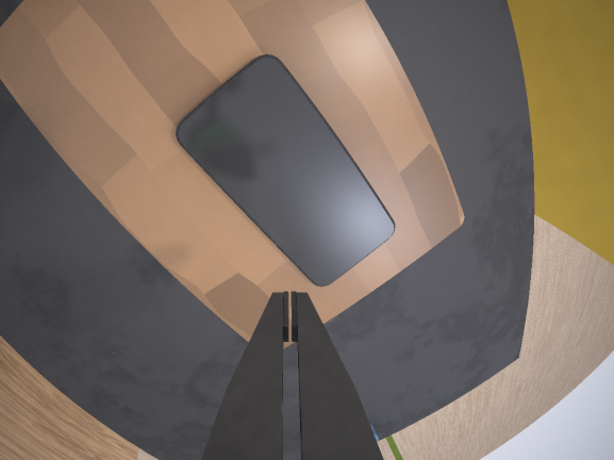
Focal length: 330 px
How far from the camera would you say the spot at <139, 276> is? about 21 cm
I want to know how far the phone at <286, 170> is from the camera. about 20 cm
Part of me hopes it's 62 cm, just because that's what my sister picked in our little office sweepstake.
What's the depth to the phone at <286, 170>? about 20 cm
